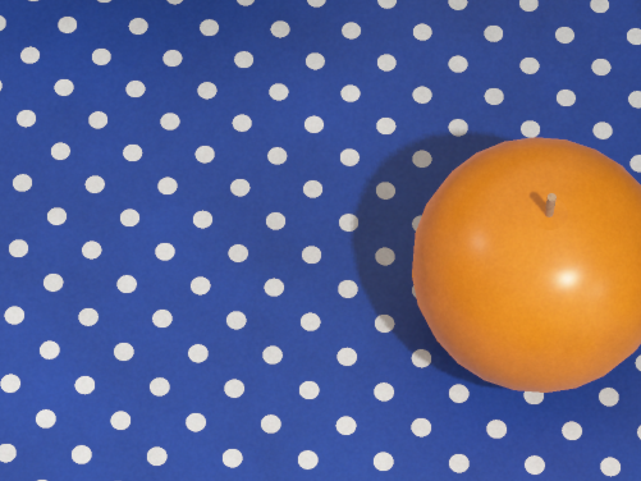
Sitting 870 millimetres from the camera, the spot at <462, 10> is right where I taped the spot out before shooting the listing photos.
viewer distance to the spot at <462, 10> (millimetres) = 870
